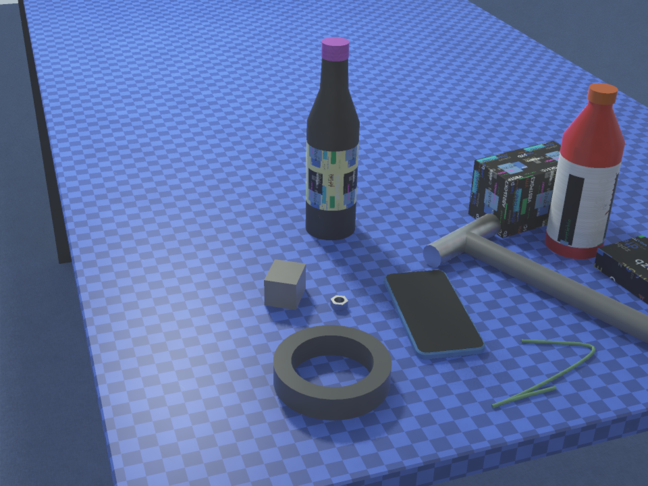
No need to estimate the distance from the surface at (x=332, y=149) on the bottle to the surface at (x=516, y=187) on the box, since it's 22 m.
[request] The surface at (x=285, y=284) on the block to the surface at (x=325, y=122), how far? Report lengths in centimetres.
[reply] 19.1 cm
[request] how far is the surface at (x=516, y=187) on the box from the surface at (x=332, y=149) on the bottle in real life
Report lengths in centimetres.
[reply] About 22.1 cm, going by the photo. Is 22 m a typo?
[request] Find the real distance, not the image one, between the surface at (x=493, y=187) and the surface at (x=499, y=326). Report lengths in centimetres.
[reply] 20.9 cm
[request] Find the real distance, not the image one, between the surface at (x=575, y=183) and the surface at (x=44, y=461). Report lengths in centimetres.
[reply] 142.3 cm
